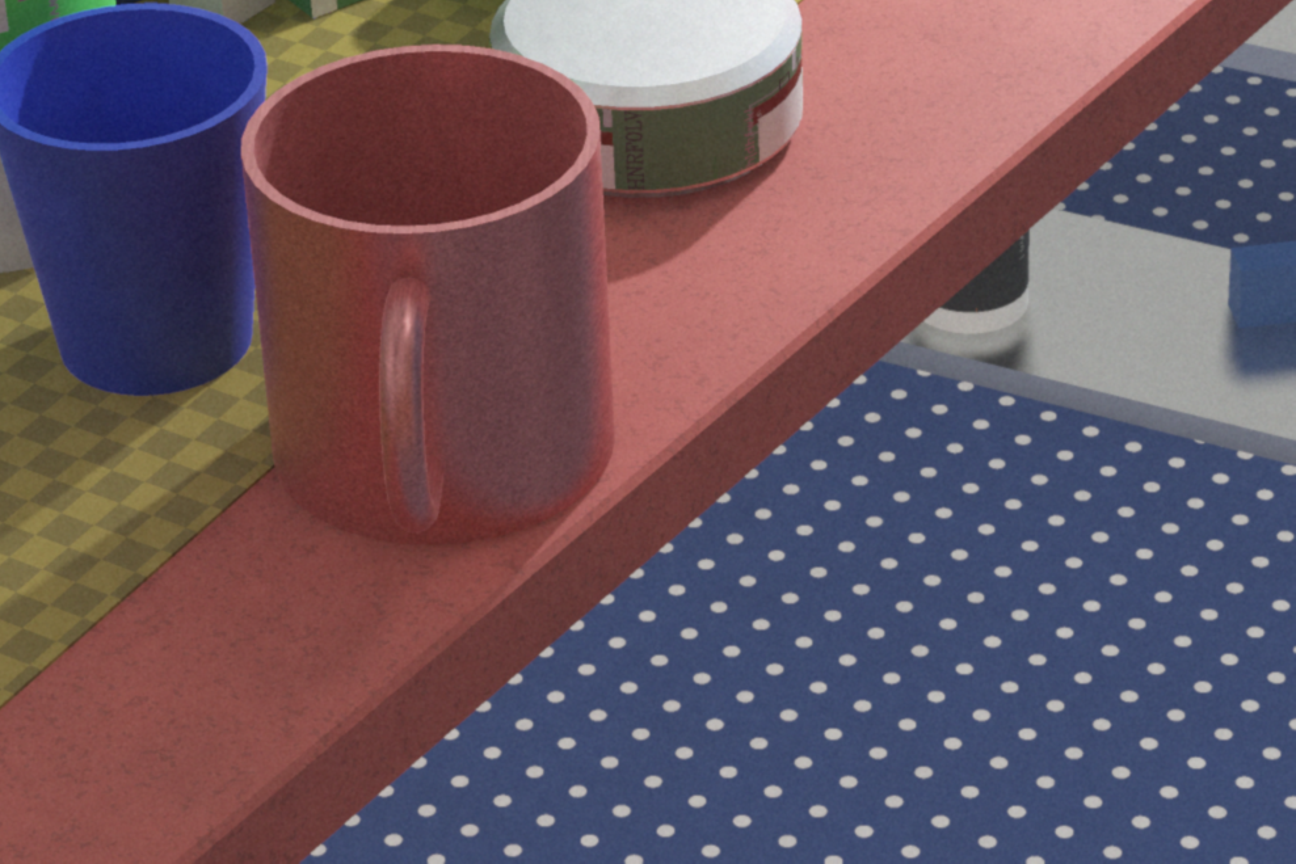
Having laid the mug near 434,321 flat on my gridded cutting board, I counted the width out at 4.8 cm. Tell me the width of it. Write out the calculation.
Actual span = 4.8 cm (as stated)
So the width is 4.8 cm.
